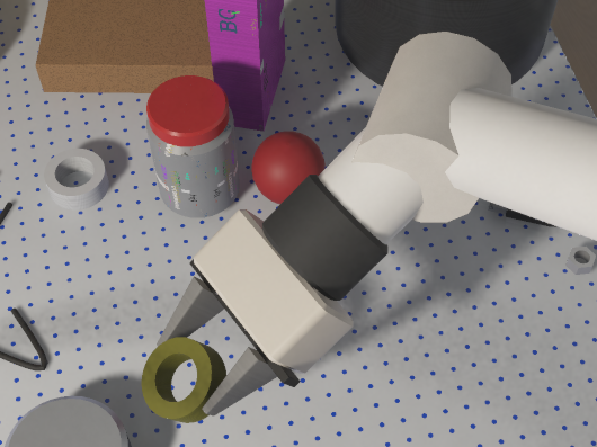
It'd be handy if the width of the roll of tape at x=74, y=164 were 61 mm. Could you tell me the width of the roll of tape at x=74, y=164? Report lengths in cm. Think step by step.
Distance from the camera ≈ 80.8 cm
Edge pixels: (47, 188), (105, 169)
Apparent span = √((105 − 47)² + (188 − 169)²) = 61 px
Focal length ≈ 990 px
Actual span = distance from the camera × apparent span ÷ focal length = 80.8 × 61 ÷ 990 = 5.0 cm
